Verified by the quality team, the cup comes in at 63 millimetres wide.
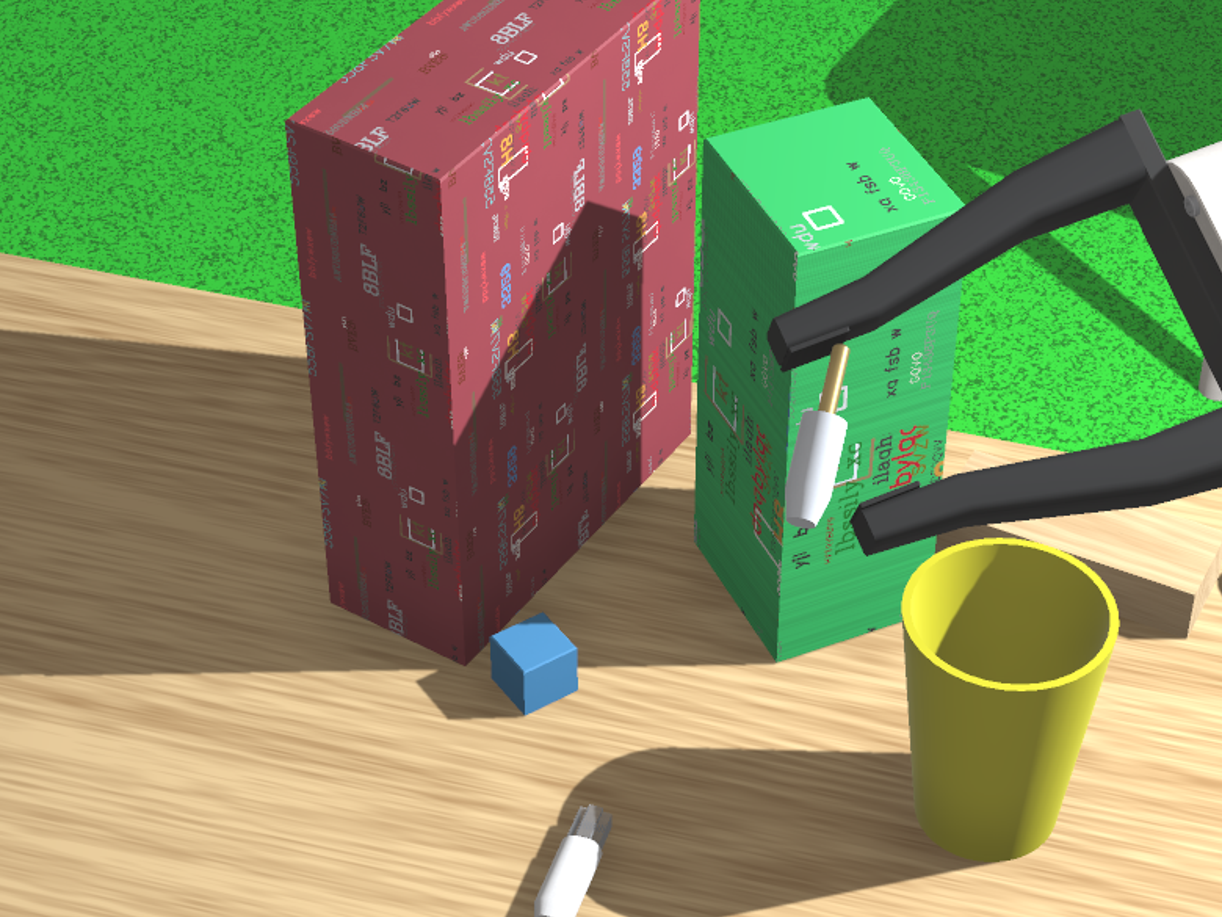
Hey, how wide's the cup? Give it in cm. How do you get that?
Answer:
Actual size ≈ 6.3 cm (your figure)
There's nothing to calculate: the width is 6.3 cm.
